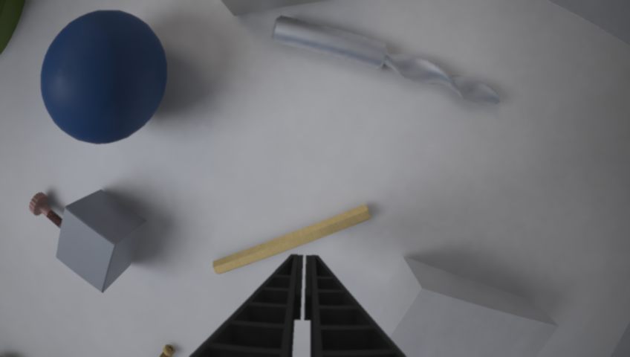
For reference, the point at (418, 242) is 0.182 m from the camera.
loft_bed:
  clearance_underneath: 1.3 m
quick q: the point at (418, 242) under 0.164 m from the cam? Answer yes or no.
No
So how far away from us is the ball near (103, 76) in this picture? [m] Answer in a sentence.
Relative to the camera, the ball near (103, 76) sits at a depth of 0.1 m.
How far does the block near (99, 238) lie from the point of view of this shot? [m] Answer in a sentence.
Seen from the camera, the block near (99, 238) lies at a depth of 0.137 m.
